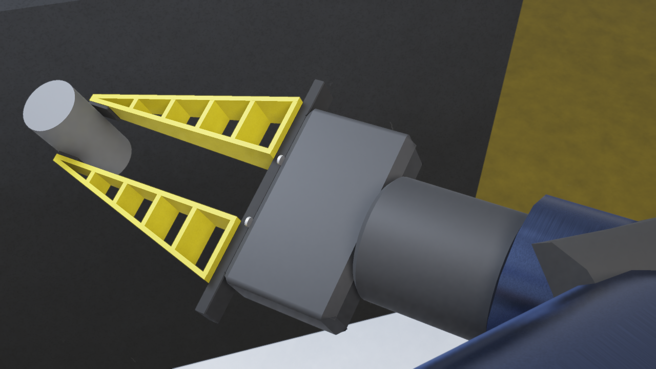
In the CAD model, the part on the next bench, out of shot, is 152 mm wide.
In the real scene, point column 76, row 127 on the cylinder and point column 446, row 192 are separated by 201 mm, point to point.
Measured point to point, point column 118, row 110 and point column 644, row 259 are 286 mm apart.
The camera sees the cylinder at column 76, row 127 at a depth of 433 mm.
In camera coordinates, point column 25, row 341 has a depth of 1004 mm.
